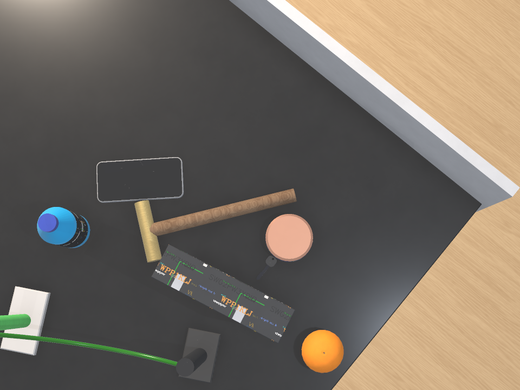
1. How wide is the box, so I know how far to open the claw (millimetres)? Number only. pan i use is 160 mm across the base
52
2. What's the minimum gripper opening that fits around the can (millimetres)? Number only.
84
